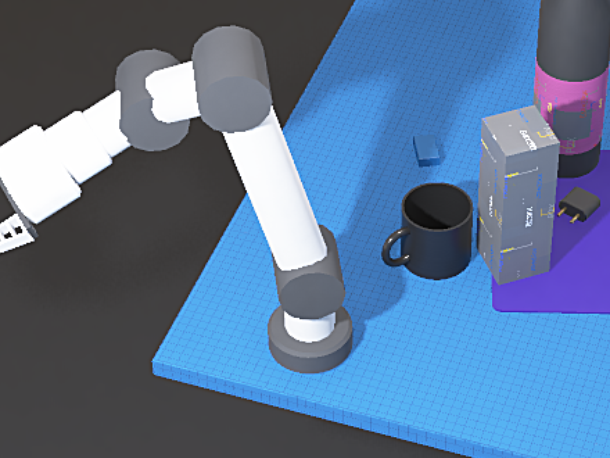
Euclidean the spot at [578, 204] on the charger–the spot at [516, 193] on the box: 0.19 m.
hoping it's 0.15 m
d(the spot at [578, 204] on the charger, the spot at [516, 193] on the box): 0.19 m.
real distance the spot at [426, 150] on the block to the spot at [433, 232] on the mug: 0.22 m.
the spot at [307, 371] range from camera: 2.23 m.
